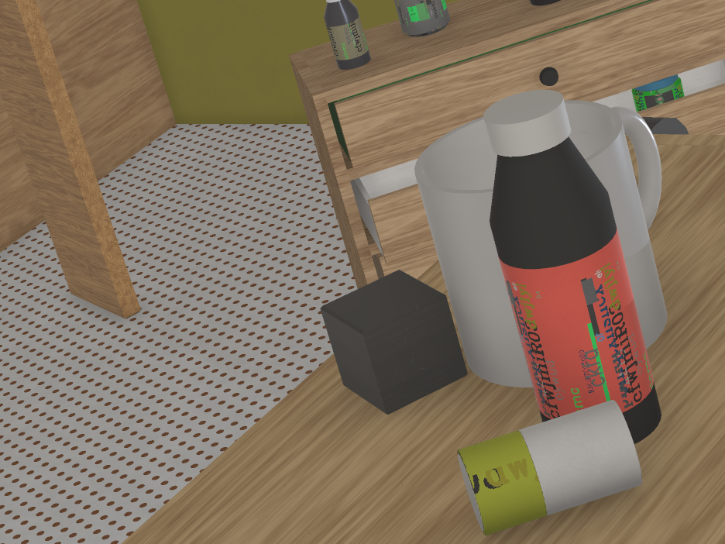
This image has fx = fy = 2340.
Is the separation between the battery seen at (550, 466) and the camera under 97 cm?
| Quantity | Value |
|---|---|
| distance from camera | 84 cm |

Yep.

